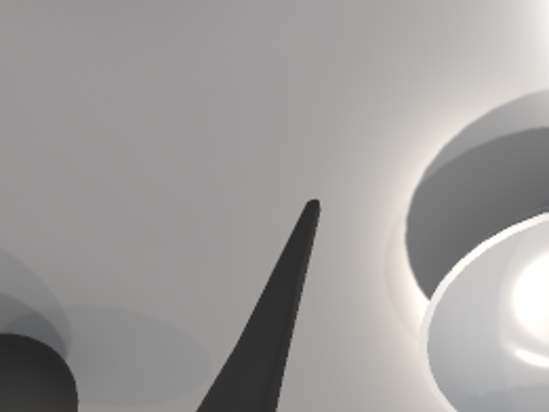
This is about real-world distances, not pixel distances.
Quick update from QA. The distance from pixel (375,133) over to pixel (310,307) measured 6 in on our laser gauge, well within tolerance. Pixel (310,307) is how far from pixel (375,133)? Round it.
From pixel (375,133) to pixel (310,307) it is 6 in.

